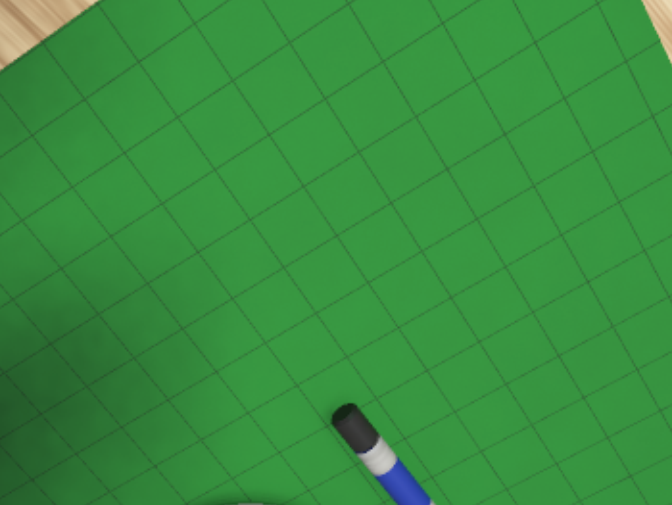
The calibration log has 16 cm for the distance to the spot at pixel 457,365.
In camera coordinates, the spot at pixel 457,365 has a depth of 16 cm.
